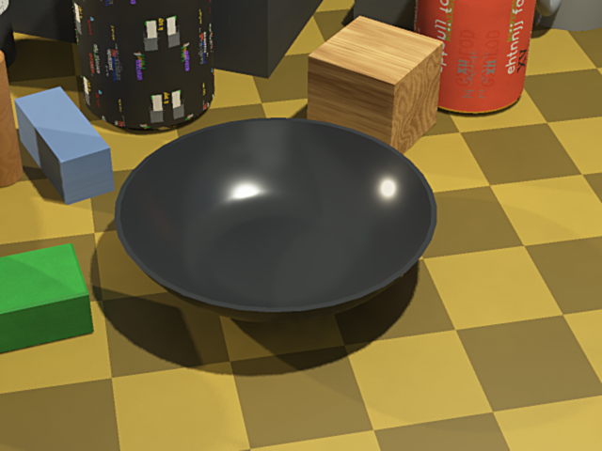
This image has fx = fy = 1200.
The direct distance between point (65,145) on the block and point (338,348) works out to 21 cm.
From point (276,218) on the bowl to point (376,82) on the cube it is 10 cm.
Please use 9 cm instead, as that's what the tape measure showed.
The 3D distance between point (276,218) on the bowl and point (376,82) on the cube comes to 9 cm.
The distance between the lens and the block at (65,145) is 62 cm.
